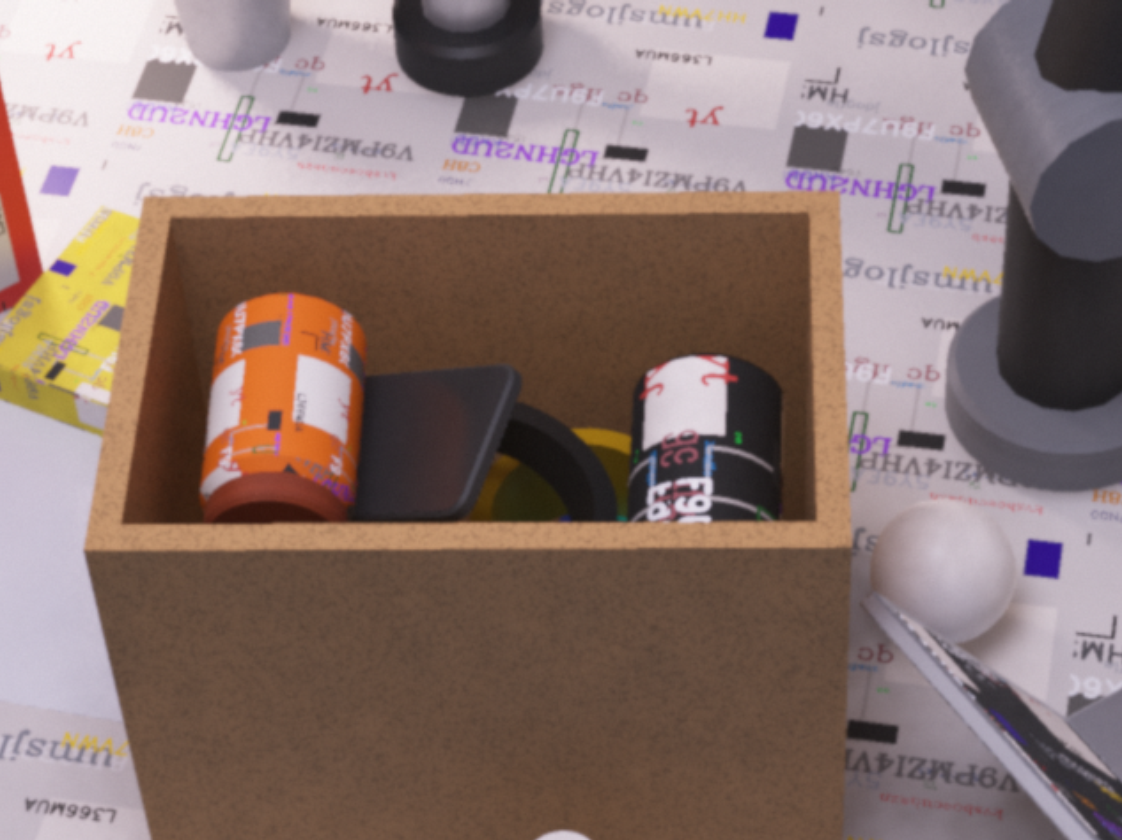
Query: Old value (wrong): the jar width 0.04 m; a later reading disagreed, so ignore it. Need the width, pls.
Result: 0.06 m
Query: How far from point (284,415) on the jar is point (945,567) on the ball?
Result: 0.32 m
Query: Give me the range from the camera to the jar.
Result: 1.36 m
